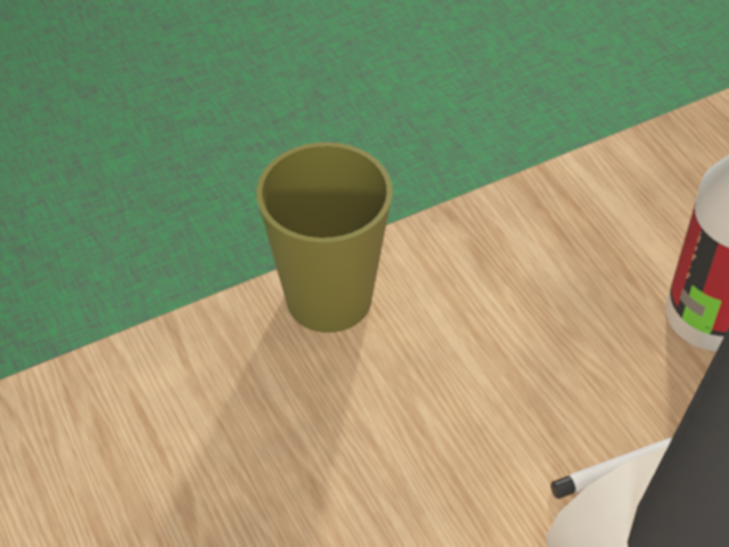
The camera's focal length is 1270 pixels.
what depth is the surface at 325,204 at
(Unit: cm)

76.9 cm or so.

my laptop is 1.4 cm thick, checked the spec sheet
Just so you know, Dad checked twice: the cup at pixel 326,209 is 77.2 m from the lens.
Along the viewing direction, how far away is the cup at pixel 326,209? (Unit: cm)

It looks closer to 77.2 cm, so I'd double-check that 77.2 m.

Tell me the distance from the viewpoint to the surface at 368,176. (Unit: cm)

About 74 cm from the camera.

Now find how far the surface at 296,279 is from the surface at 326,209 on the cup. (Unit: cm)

Close to 6 cm.

